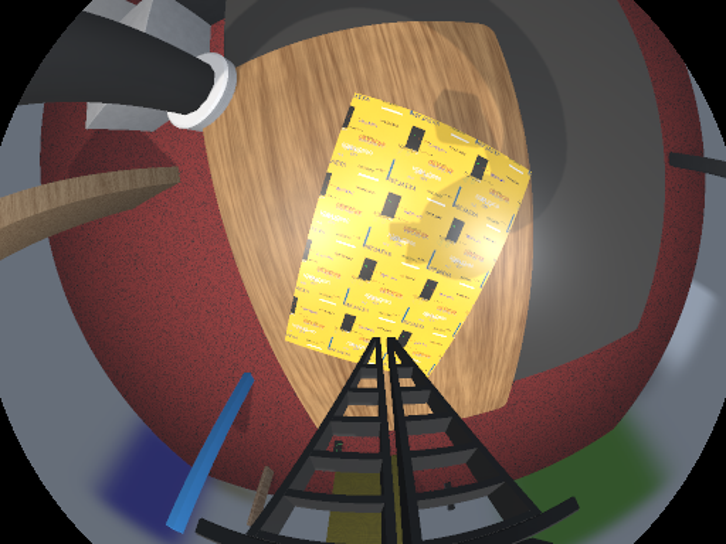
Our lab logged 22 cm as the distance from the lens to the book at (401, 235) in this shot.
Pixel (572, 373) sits 161 cm from the camera.
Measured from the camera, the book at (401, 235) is 22 cm away.
